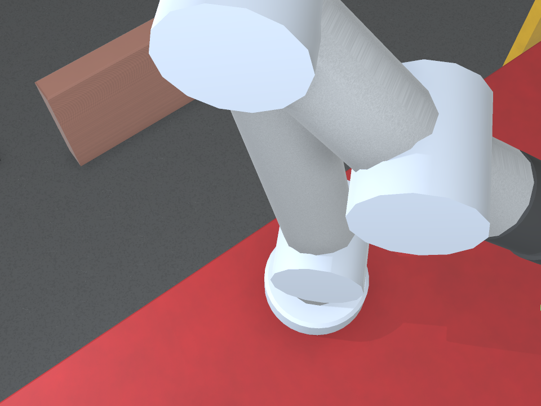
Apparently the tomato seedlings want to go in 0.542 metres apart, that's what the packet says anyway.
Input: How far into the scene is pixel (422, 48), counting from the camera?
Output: 2.106 metres
